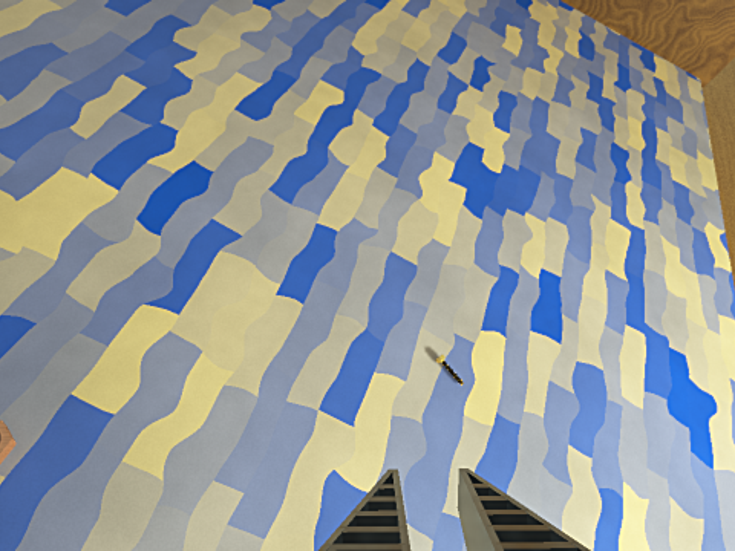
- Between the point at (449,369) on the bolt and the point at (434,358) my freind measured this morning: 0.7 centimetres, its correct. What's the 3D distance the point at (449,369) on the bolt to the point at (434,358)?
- 0.7 centimetres
